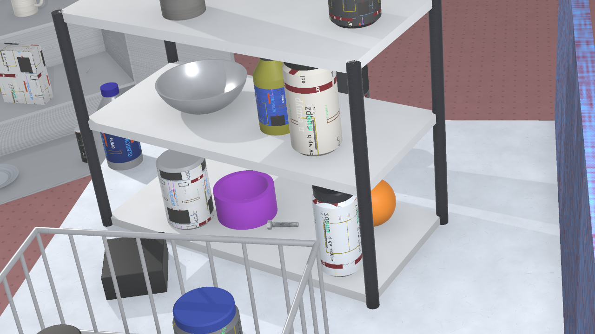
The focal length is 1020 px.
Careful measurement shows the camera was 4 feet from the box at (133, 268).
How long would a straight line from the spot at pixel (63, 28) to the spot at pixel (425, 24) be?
8.6 feet
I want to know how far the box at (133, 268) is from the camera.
4 feet
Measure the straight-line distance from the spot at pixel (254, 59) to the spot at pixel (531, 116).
3.4 feet
